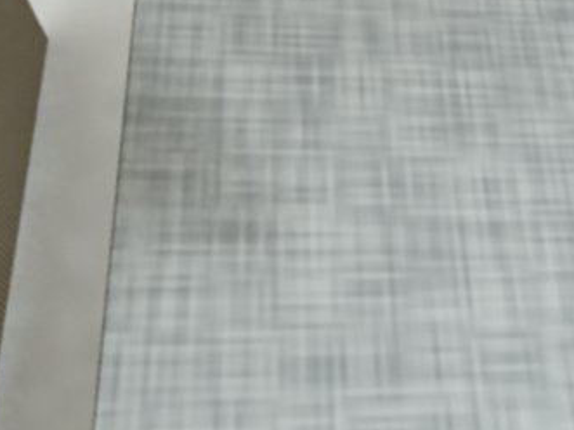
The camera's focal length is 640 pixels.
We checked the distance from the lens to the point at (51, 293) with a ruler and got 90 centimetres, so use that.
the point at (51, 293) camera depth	90 centimetres
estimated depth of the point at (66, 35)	109.6 centimetres
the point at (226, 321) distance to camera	23.6 centimetres
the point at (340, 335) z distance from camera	23.3 centimetres
